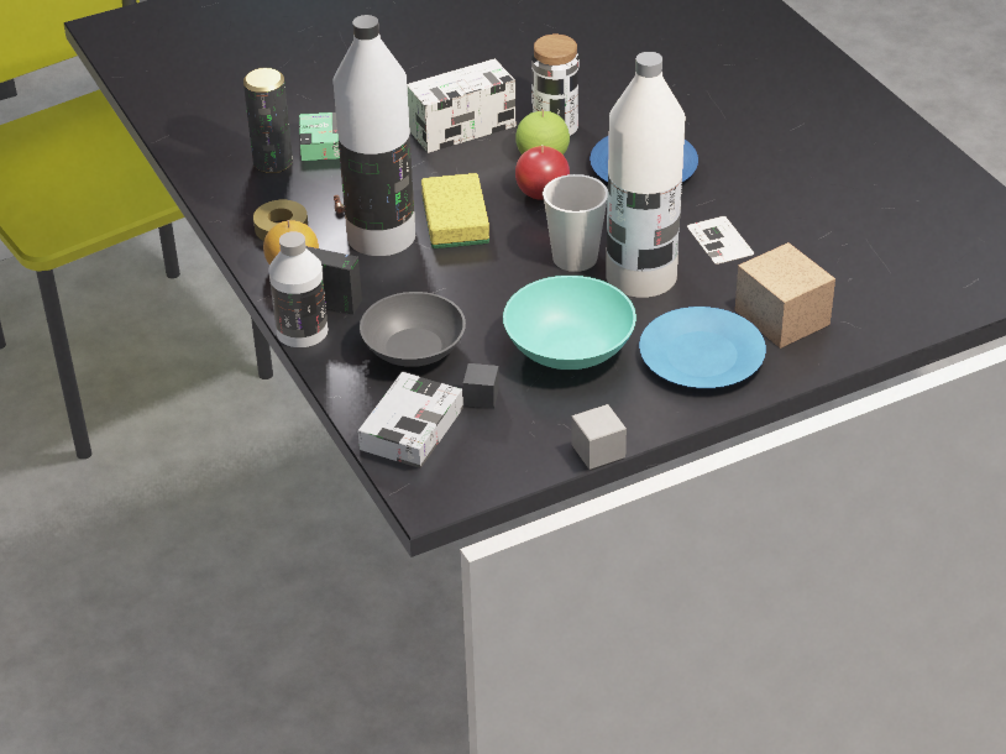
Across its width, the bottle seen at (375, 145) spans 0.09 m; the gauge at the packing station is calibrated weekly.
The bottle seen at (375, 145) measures 0.09 m across.
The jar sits 2.76 m from the camera.
